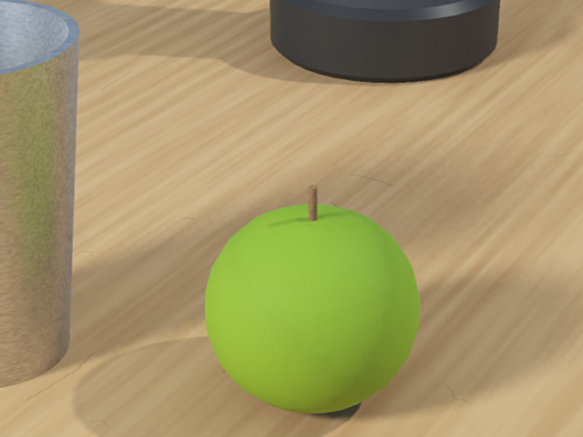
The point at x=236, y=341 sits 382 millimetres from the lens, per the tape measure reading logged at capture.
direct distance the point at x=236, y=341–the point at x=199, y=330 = 66 millimetres
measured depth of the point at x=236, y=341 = 382 millimetres
